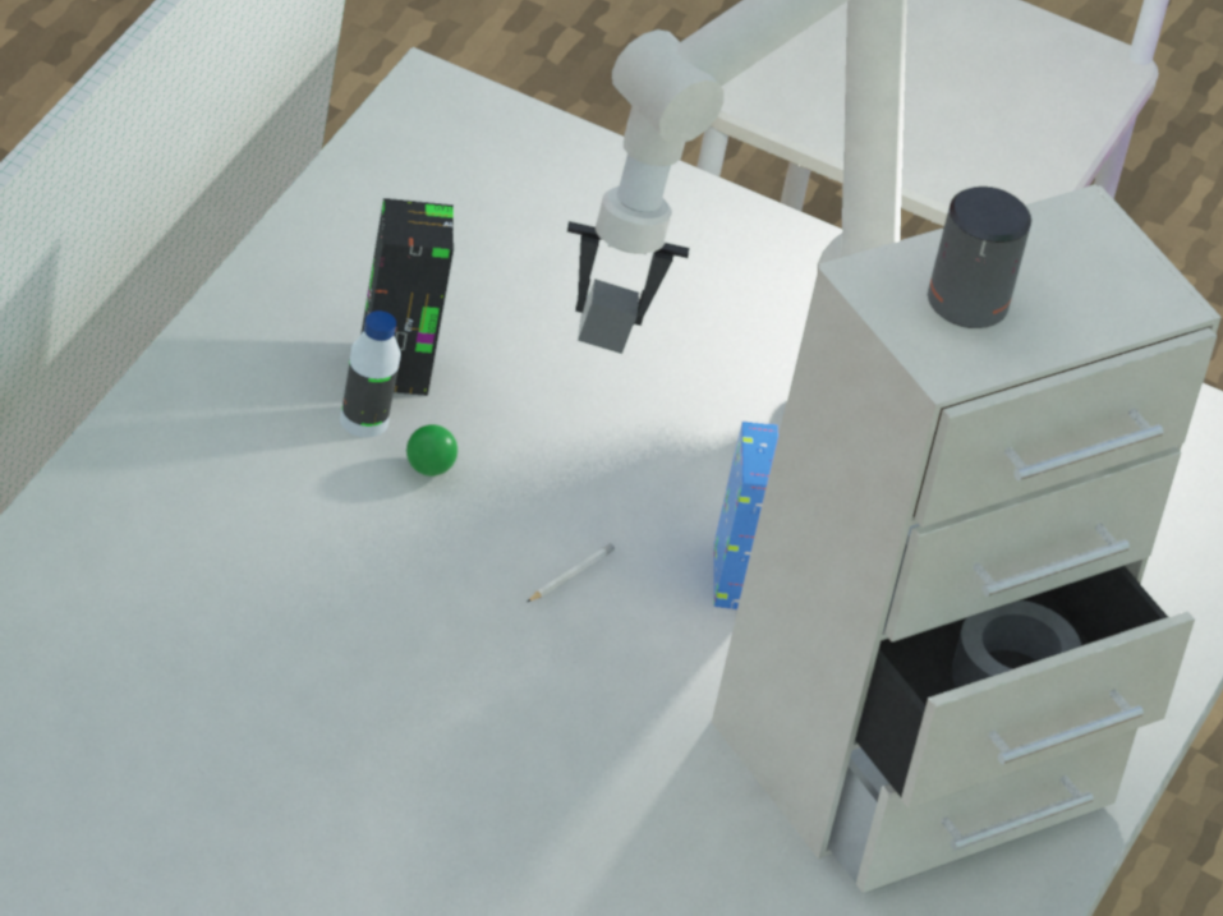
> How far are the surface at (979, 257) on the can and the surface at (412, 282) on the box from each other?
83 cm.
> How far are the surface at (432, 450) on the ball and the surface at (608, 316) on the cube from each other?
28 cm.
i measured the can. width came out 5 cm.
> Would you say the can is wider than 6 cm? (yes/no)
No.
